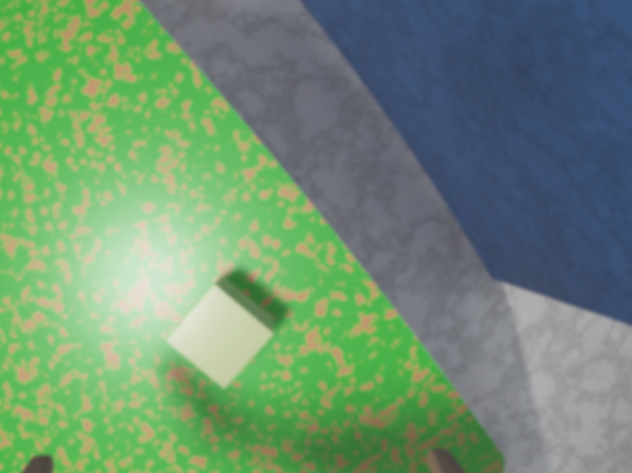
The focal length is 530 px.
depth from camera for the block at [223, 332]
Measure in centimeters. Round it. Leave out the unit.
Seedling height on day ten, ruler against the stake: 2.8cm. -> 18
